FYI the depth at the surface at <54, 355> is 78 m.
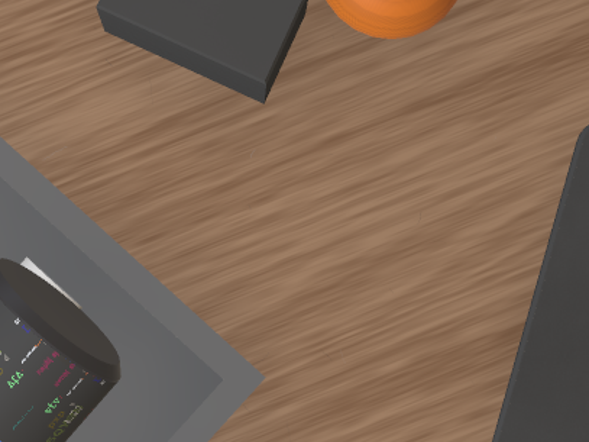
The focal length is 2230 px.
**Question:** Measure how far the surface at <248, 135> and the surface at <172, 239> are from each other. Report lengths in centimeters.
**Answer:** Approximately 5.3 cm

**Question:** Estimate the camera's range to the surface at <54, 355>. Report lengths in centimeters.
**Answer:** About 78.1 cm, going by the photo. Is 78 m a typo?

